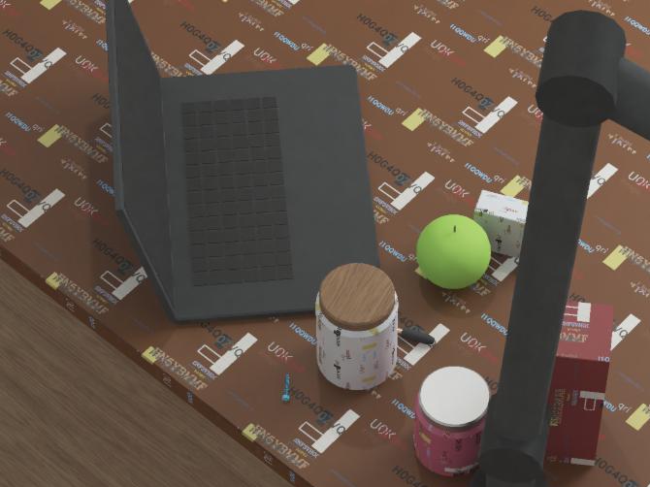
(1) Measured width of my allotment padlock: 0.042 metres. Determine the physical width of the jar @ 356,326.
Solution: around 0.09 metres
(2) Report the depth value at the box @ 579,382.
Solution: around 2.55 metres
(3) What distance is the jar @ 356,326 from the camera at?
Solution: around 2.62 metres
